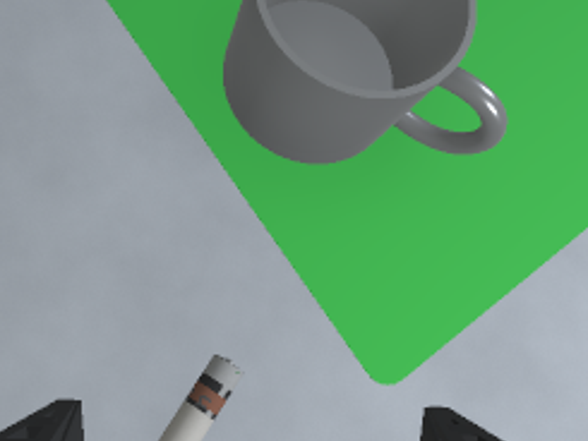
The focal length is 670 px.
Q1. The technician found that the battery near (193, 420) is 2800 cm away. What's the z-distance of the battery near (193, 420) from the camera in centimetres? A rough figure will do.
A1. It looks closer to 26 cm, so I'd double-check that 2800 cm.

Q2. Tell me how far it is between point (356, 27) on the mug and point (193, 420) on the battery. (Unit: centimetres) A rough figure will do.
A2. 20 cm

